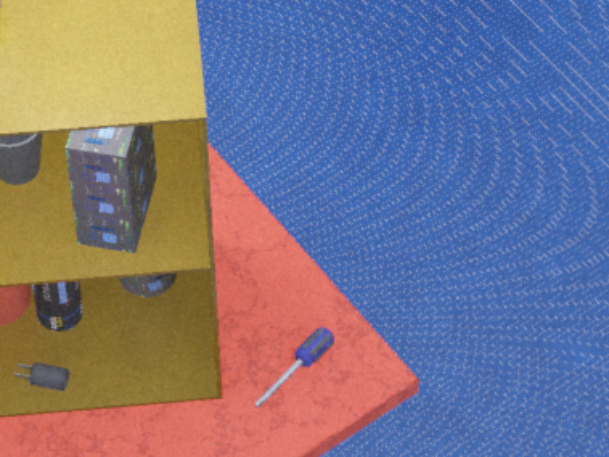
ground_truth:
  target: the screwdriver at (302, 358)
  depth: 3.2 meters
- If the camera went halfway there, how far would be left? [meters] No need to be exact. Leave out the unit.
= 1.6
